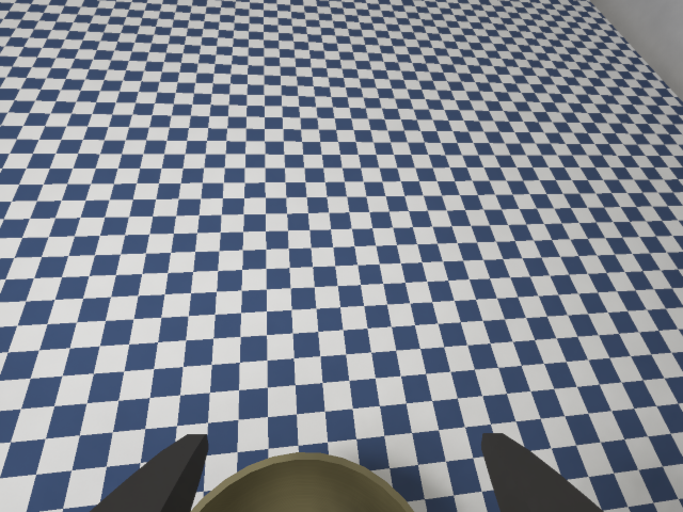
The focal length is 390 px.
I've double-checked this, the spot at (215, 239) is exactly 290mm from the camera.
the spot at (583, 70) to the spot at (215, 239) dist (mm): 491
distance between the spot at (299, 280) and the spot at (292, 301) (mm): 18
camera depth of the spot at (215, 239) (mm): 290
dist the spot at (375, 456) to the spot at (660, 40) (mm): 653
